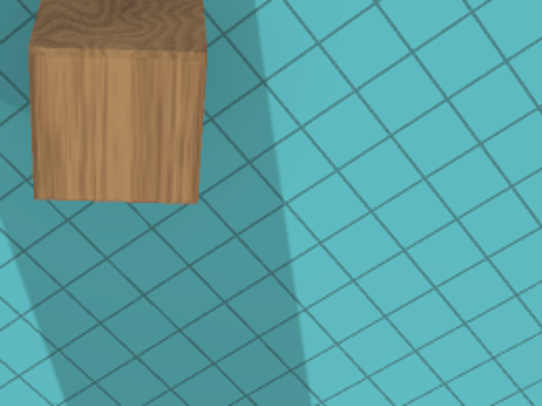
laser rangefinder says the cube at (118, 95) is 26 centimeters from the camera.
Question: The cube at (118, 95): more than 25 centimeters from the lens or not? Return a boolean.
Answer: True

